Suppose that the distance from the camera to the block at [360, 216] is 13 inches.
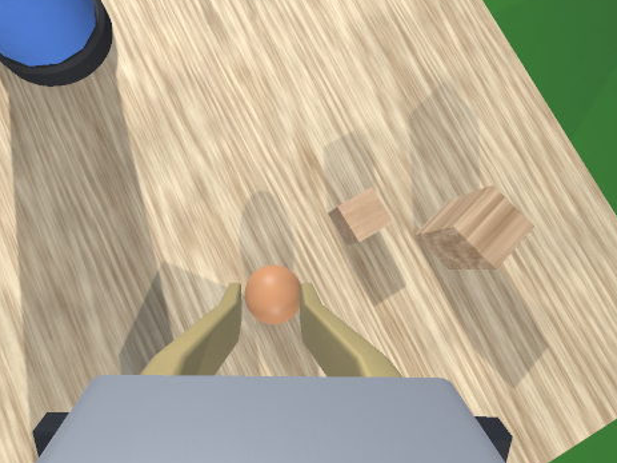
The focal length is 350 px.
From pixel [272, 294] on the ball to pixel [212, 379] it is 8 inches.
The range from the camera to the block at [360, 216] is 13 inches.
